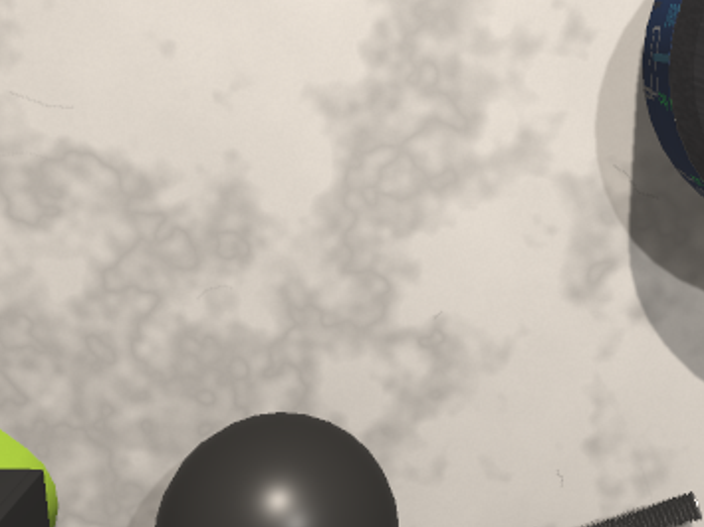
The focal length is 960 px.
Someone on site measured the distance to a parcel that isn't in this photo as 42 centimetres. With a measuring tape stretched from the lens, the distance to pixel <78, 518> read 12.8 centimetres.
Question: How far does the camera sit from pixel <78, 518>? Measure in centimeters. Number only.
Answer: 12.8

